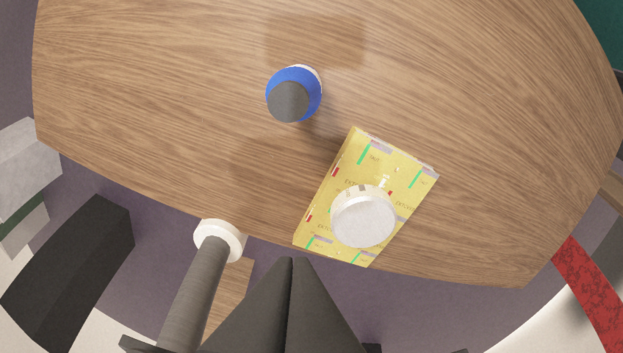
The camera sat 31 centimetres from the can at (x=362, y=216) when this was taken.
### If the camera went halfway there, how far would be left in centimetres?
That comes to 15.5 centimetres.

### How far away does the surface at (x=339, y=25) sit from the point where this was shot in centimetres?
The camera is 25.5 centimetres from the surface at (x=339, y=25).

